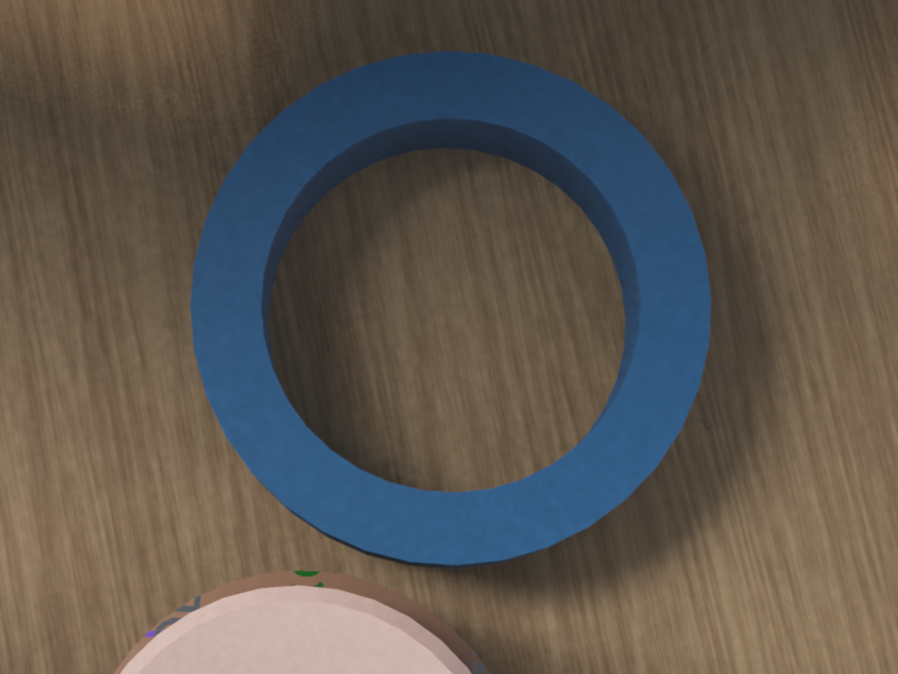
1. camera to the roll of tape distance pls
380 millimetres
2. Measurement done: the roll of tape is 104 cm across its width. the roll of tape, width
Roughly 104 millimetres. The 104 cm figure must have the wrong number or unit.
